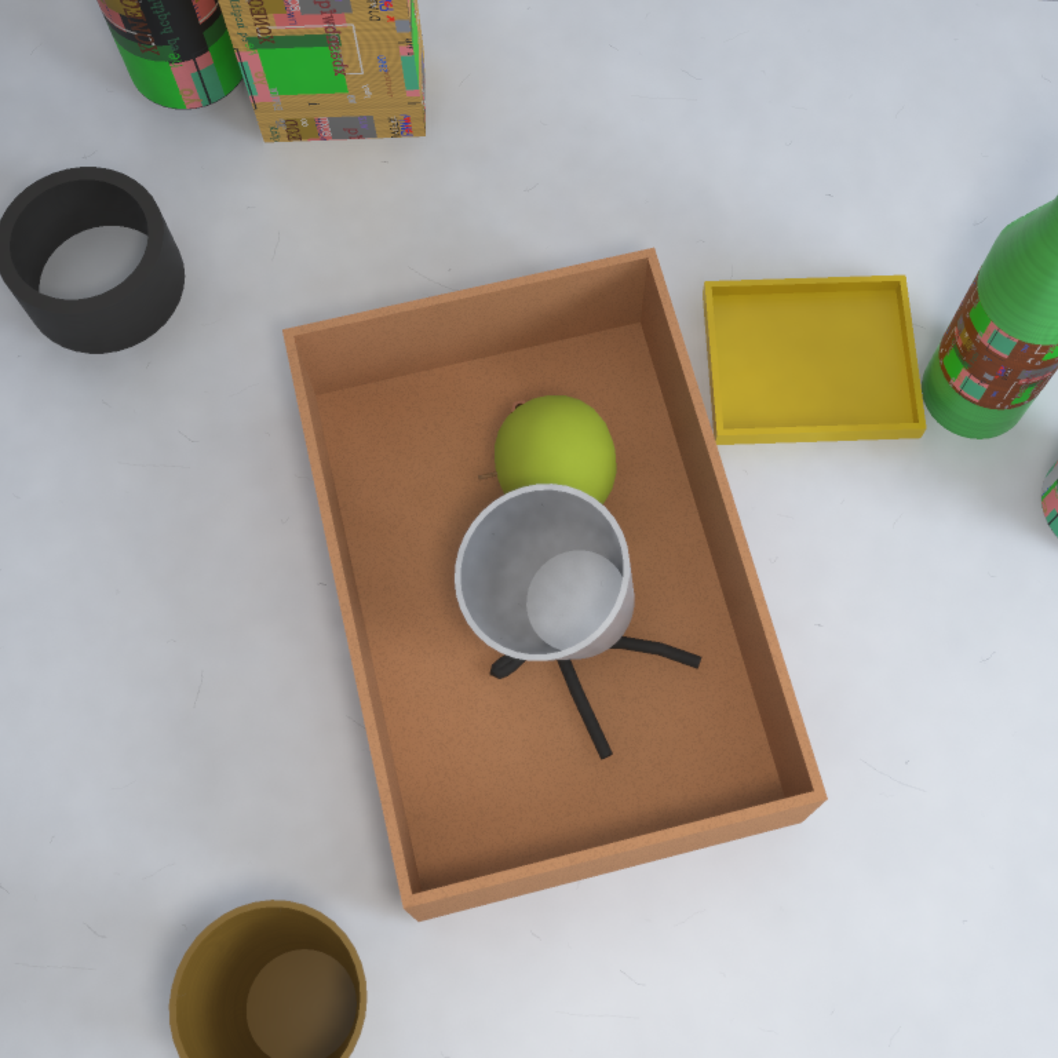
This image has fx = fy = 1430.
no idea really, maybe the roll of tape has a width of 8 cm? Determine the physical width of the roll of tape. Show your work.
Distance from the camera ≈ 78.5 cm
Edge pixels: (15, 298), (165, 223)
Apparent size = sqrt((165 - 15)^2 + (298 - 223)^2) = 168 px
Physical size = distance from the camera * apparent size / focal length = 78.5 * 168 / 1430 = 9.2 cm
